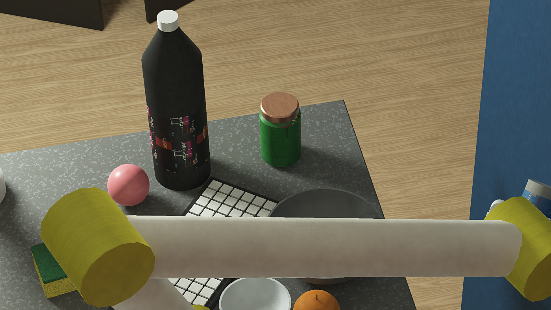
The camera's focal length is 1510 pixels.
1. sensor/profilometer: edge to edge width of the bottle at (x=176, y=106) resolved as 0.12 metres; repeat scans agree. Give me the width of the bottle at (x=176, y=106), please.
0.12 metres
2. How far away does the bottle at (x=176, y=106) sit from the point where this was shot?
3.03 metres
